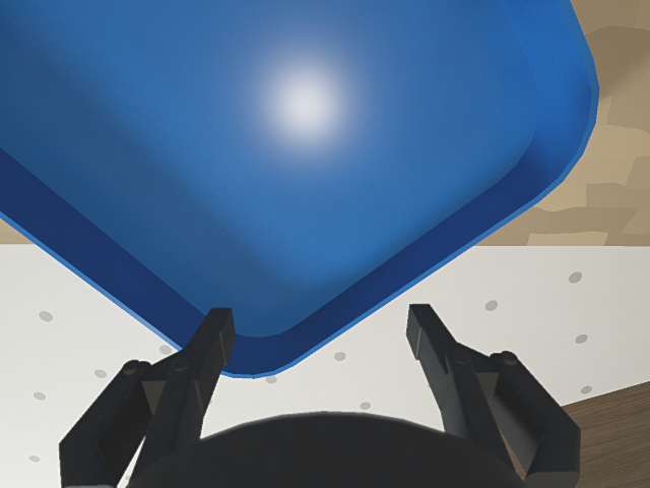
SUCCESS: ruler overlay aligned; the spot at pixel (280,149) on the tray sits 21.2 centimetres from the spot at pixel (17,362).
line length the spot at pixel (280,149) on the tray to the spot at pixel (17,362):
21.2 centimetres
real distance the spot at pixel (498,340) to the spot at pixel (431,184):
11.5 centimetres
